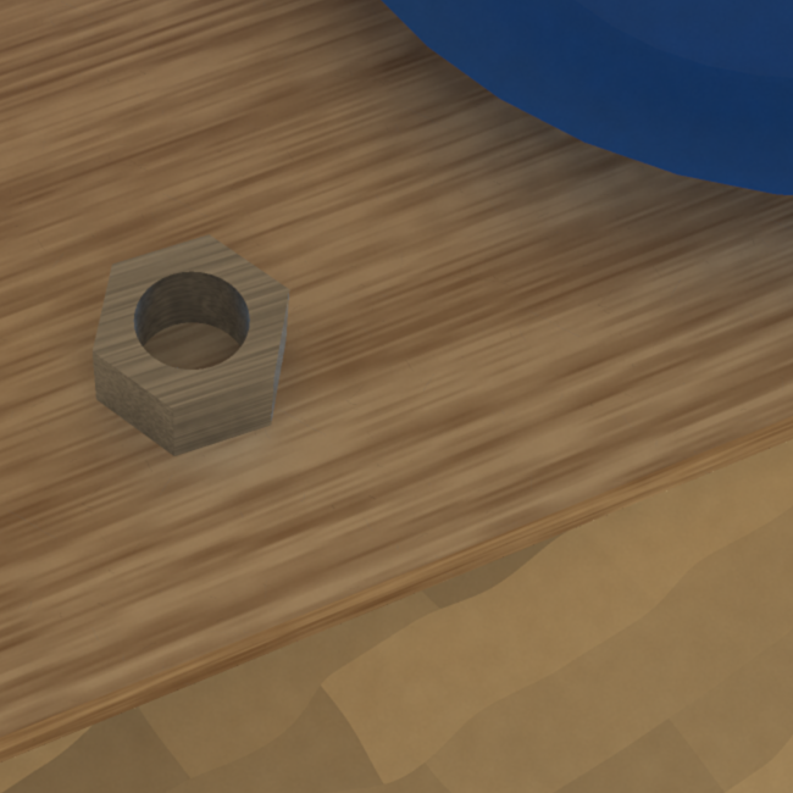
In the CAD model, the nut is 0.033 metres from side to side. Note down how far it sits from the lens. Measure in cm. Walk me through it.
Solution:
True size ≈ 3.3 cm, as given
Edge pixels: (97, 328), (280, 360)
Apparent size = √((280 - 97)² + (360 - 328)²) = 186 px
Focal length ≈ 2180 px
Distance = focal length · true size / apparent size = 2180 · 3.3 / 186 = 38.7 cm
